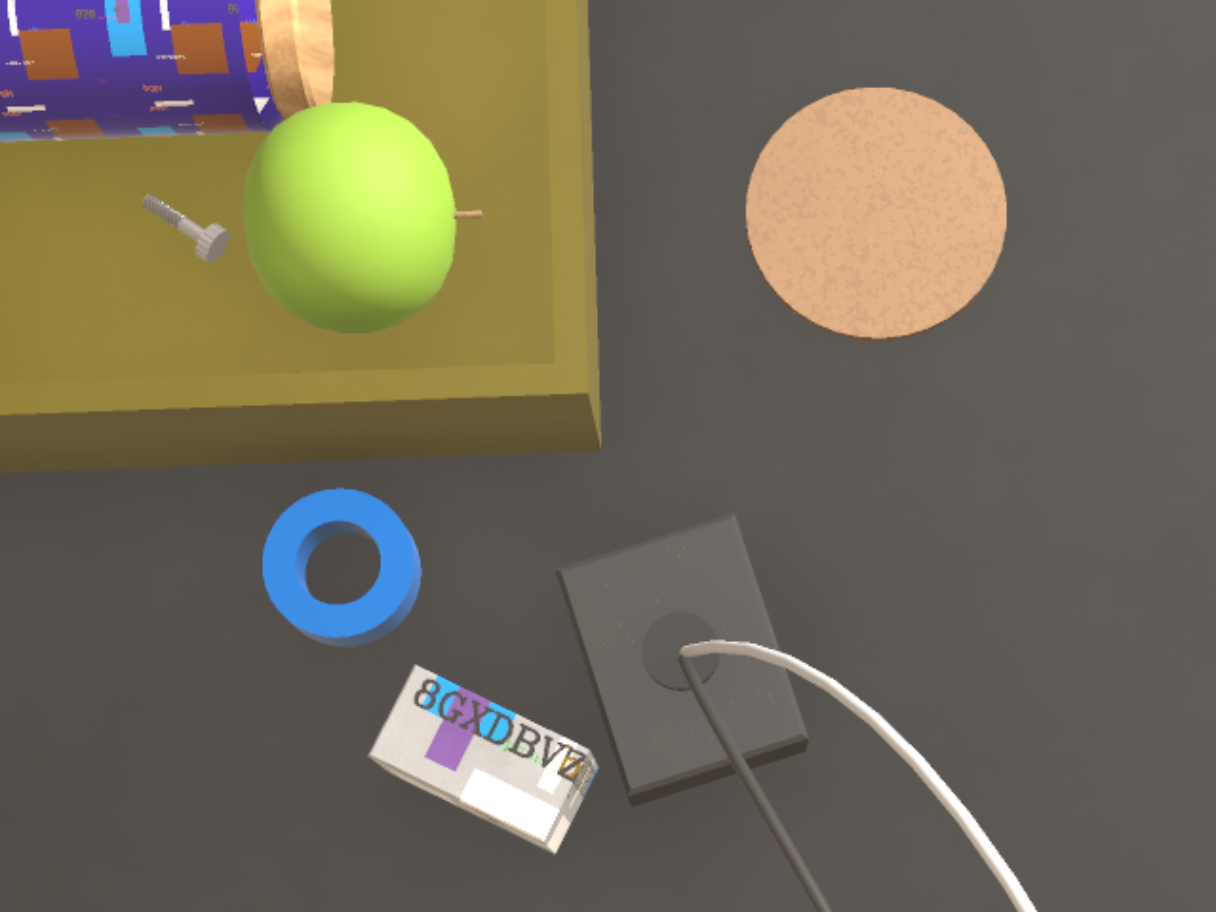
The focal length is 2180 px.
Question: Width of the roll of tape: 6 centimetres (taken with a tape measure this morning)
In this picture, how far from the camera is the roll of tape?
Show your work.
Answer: Actual size: about 6.0 cm (your figure)
Endpoints: (286, 511), (399, 624)
Size in the image = sqrt((399 - 286)^2 + (624 - 511)^2) = 160 px
Distance = focal length * actual size / size in the image = 2180 * 6.0 / 160 = 81.8 cm
